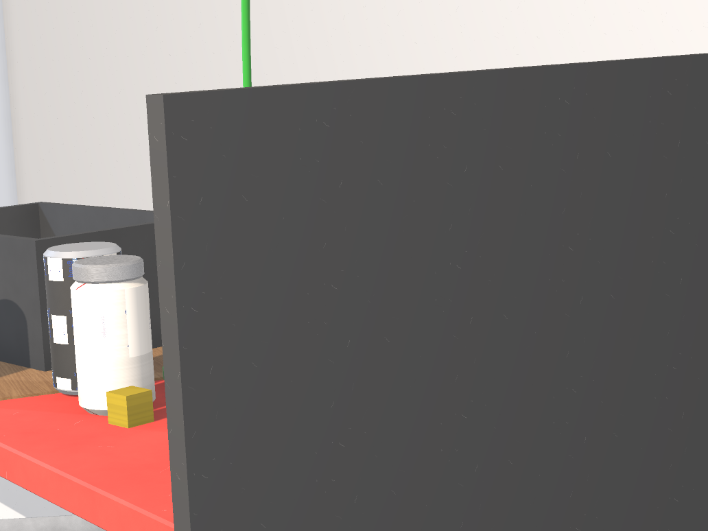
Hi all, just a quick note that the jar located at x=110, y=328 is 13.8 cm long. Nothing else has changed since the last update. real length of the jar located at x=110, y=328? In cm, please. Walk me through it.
Real size = 13.8 cm (from the question)
There's nothing to calculate: the length is 13.8 cm.
